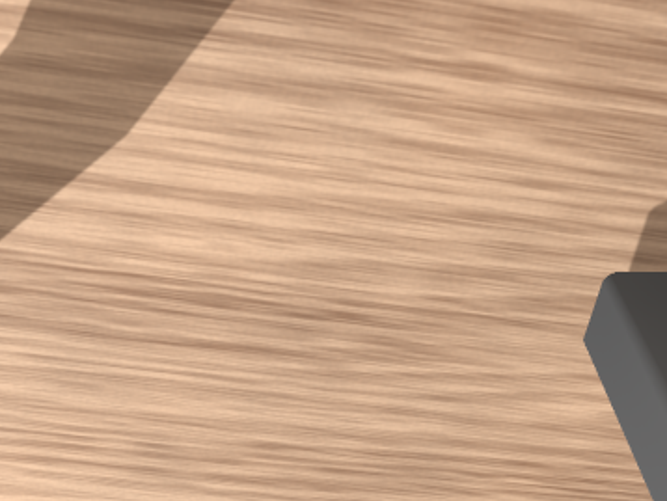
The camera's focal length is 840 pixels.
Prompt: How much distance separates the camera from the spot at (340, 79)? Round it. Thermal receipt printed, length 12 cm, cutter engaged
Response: about 10 cm

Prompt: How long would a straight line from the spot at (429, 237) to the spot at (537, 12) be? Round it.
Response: about 3 cm

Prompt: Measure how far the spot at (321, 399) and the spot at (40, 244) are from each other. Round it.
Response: about 5 cm

